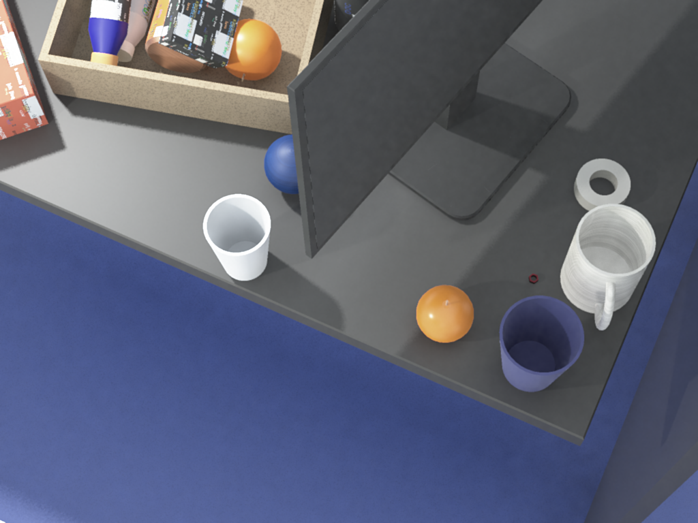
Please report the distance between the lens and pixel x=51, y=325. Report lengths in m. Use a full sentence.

The depth of pixel x=51, y=325 is 2.13 m.

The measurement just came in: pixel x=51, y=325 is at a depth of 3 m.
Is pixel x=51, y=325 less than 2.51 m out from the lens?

no

